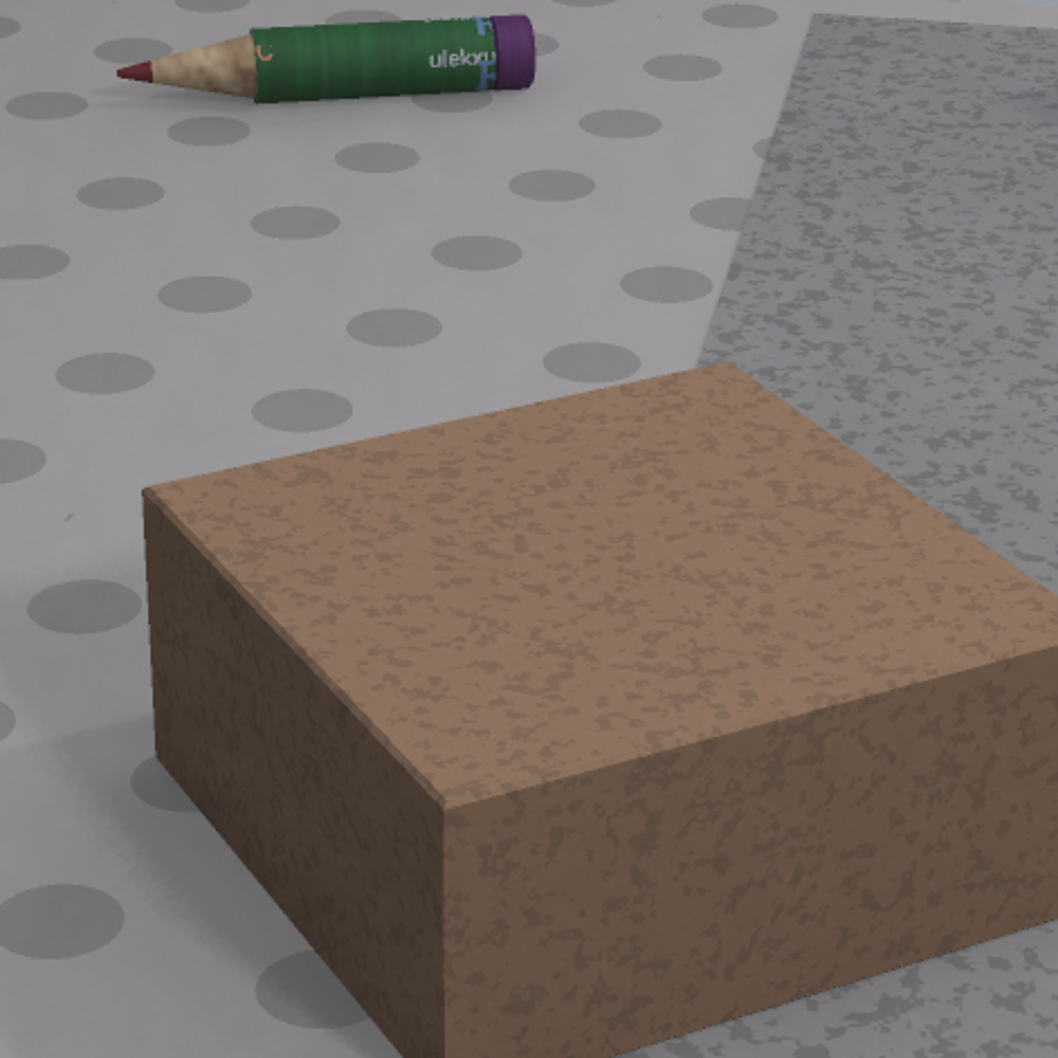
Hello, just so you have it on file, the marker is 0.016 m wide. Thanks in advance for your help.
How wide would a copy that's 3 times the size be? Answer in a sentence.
That would be 0.048 m.
